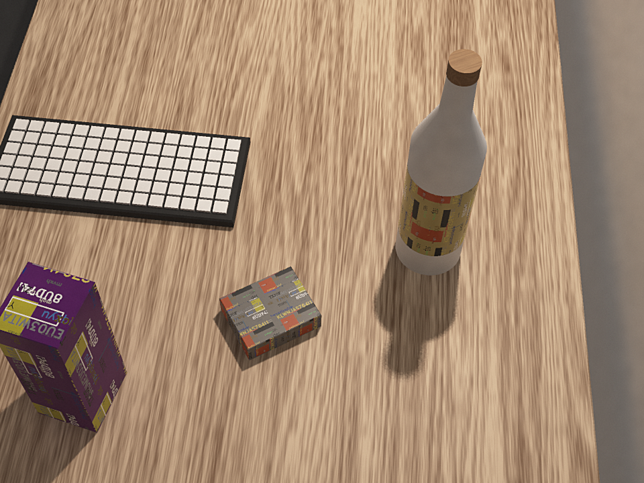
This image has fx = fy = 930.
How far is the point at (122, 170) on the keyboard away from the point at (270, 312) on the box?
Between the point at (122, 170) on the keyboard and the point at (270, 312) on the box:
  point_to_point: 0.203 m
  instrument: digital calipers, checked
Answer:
0.203 m
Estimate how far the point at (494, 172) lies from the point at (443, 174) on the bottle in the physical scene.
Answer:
0.192 m
